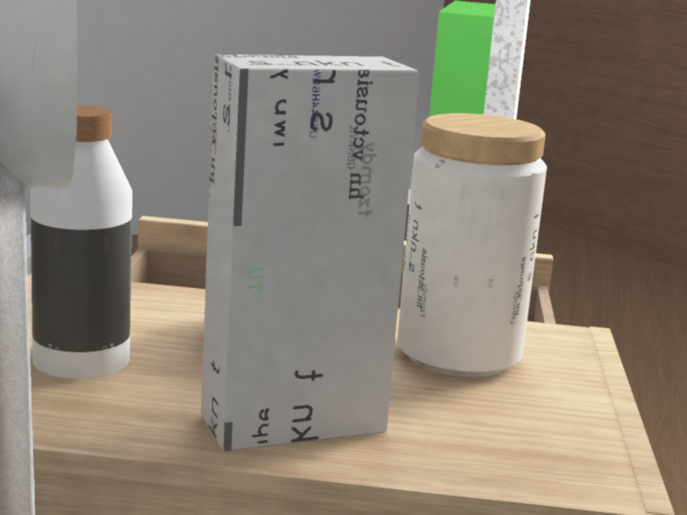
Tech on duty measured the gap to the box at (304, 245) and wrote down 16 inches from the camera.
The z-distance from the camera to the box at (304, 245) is 16 inches.
